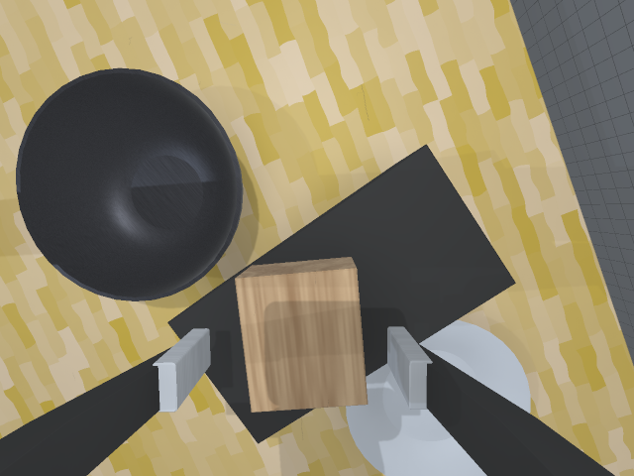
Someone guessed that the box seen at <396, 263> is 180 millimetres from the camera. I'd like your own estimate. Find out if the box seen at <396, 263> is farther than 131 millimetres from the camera yes
